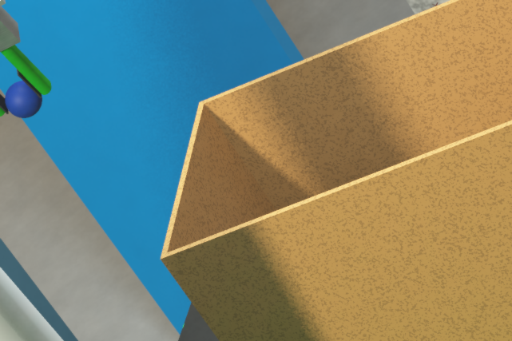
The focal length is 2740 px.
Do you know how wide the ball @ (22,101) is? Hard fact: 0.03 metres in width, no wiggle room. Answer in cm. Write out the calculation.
Real span ~ 3.0 cm, as given
Answer: 3.0 cm
